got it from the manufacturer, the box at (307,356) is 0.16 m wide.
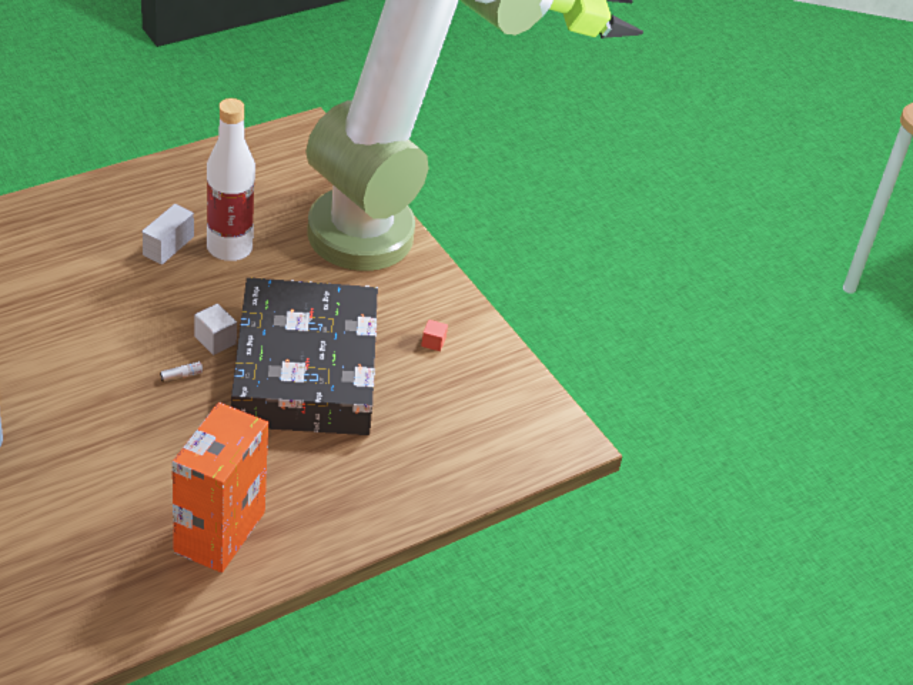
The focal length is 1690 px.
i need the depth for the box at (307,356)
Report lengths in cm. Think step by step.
True span ≈ 16.0 cm (your figure)
Edges: (237, 351), (374, 361)
Apparent span = √((374 − 237)² + (361 − 351)²) = 137 px
Depth = focal length × true span ÷ apparent span = 1690 × 16.0 ÷ 137 = 197.4 cm
